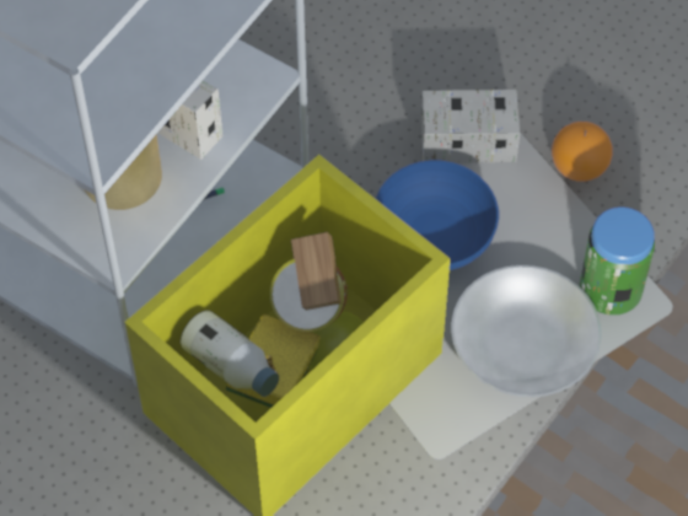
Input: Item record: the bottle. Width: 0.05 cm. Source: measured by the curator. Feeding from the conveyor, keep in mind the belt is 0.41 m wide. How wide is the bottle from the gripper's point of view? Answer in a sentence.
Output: Roughly 0.05 m. The 0.05 cm figure must have the wrong number or unit.
